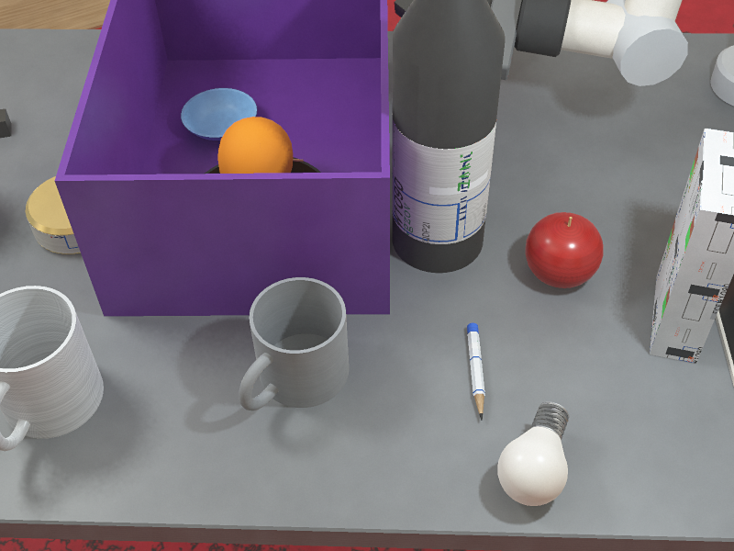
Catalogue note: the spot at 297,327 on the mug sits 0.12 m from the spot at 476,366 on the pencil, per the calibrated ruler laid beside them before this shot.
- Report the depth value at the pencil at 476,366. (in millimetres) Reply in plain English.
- 618 mm.
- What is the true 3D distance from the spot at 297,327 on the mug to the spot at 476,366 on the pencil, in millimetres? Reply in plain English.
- It comes to 120 mm.
